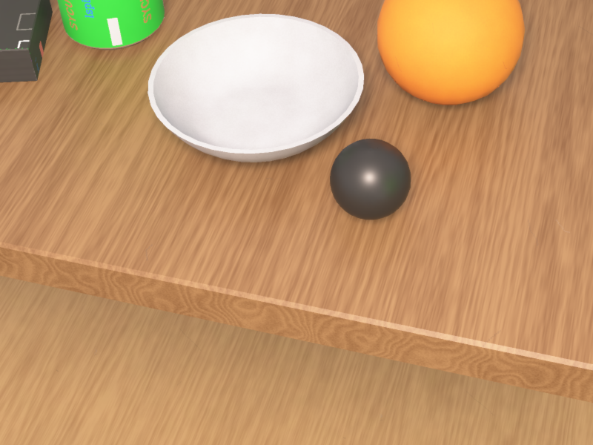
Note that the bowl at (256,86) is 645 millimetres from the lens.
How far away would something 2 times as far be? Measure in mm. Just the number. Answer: 1290
